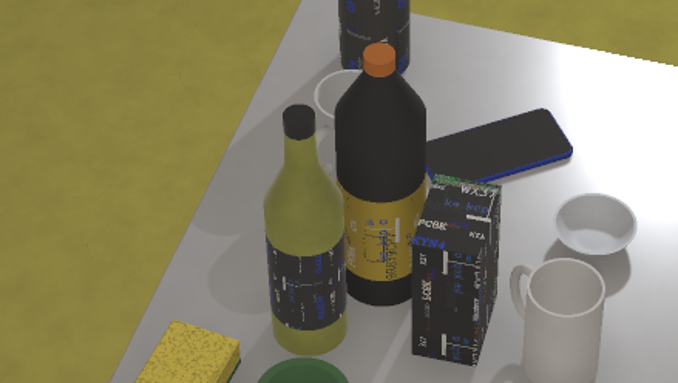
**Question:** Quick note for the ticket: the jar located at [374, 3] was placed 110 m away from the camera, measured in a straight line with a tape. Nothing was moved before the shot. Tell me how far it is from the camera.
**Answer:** It looks closer to 2.37 m, so I'd double-check that 110 m.

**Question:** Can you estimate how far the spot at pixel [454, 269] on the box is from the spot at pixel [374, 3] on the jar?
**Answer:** 0.4 m

